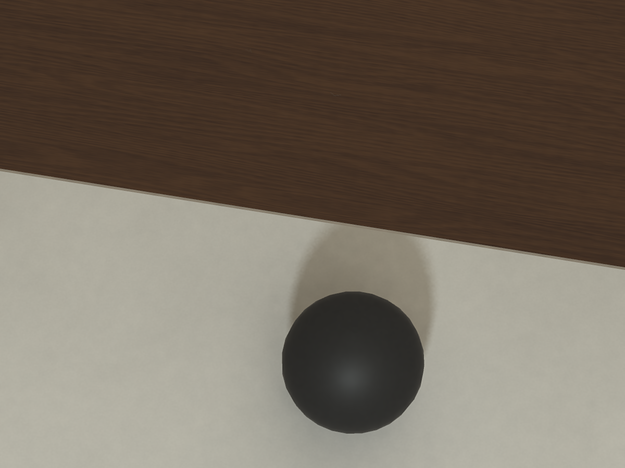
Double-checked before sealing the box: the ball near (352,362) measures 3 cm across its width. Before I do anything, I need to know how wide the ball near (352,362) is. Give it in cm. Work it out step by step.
Real size = 3.0 cm (from the question)
So the width is 3.0 cm.
